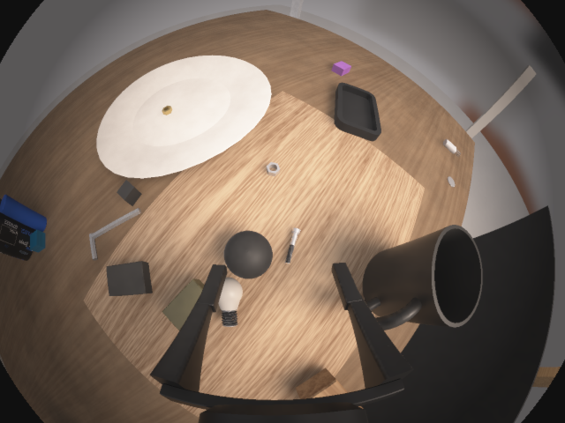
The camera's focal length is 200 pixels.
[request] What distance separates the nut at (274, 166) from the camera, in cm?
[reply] The camera is 20.9 cm from the nut at (274, 166).
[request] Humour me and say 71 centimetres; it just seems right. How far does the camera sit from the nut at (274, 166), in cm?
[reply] That's 20.9 cm.
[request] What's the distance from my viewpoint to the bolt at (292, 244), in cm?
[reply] That's 17.9 cm.
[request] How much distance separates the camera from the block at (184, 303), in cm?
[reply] Estimated at 13.5 cm.
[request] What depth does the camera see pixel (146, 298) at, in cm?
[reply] Approximately 14.7 cm.
